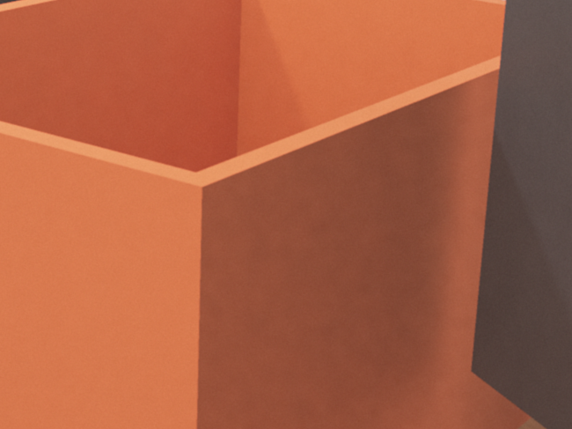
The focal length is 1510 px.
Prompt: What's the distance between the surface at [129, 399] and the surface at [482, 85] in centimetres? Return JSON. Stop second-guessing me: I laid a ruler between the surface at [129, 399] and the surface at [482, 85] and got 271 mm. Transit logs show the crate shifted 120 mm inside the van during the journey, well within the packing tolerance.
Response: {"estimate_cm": 27.1}

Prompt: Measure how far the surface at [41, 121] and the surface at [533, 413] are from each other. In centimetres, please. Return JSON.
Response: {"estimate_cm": 36.8}

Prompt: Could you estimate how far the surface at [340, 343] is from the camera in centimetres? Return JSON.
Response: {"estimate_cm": 74}

